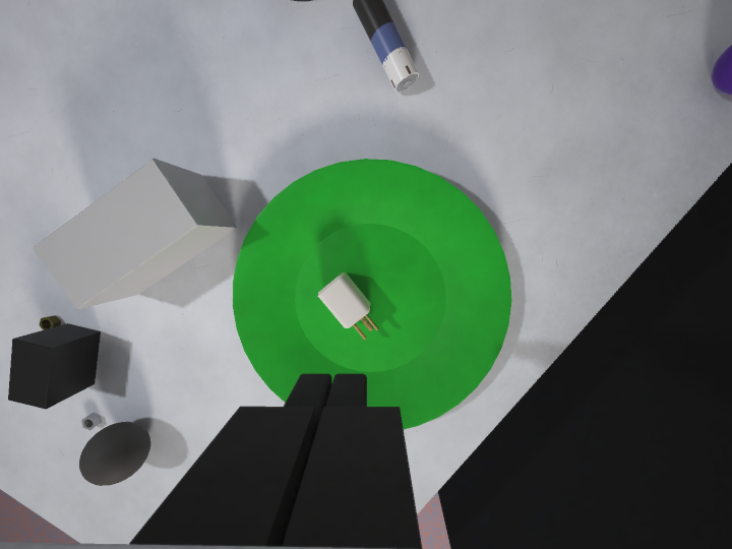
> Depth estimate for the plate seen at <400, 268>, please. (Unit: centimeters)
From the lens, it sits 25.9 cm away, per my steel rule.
25.9 centimeters
